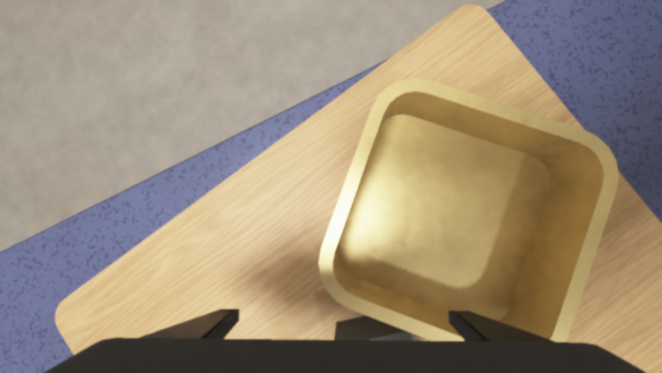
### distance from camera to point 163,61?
117.3 cm

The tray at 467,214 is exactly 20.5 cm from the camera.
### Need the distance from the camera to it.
20.5 cm

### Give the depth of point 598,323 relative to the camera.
19.9 cm

